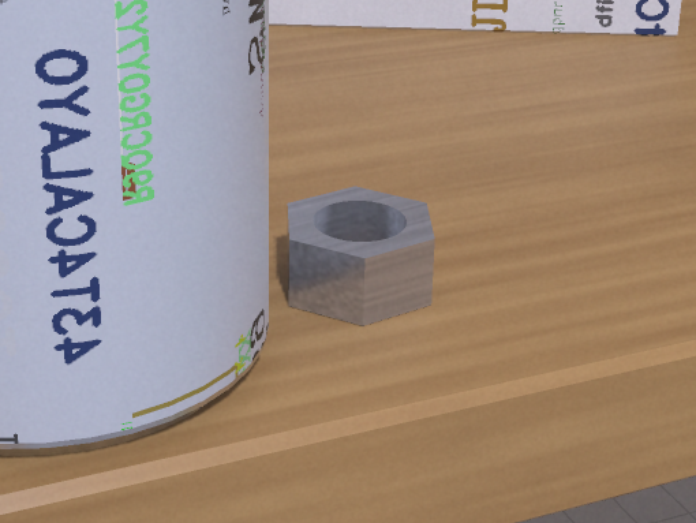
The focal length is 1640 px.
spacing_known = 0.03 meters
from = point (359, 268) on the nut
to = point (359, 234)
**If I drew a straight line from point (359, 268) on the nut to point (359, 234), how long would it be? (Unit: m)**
0.03

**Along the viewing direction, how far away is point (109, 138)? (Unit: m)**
0.292

